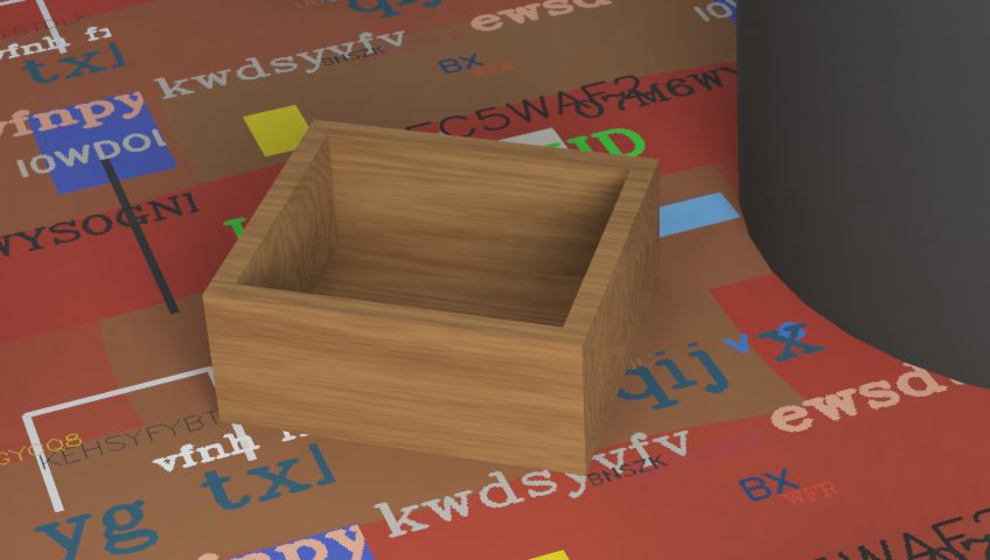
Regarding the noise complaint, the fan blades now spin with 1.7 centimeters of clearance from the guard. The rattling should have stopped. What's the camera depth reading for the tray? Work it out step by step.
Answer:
True span ≈ 10.8 cm
Endpoints: (225, 259), (644, 321)
Apparent span = √((644 - 225)² + (321 - 259)²) = 424 px
Focal length ≈ 2440 px
Distance = focal length · true span / apparent span = 2440 · 10.8 / 424 = 62.2 cm
